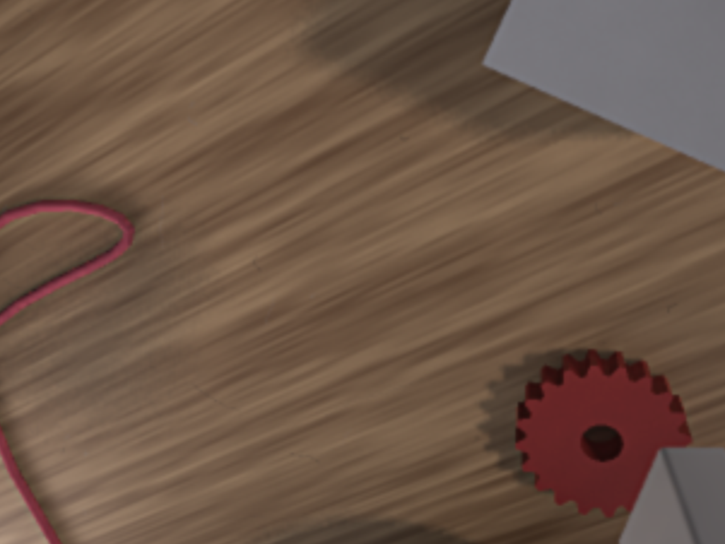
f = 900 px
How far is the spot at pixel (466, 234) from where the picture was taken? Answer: about 229mm
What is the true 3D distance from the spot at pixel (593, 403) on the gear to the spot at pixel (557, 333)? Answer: about 19mm
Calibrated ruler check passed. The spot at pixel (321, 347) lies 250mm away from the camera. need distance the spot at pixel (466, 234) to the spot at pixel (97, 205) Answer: about 101mm
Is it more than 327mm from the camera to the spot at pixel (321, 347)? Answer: no
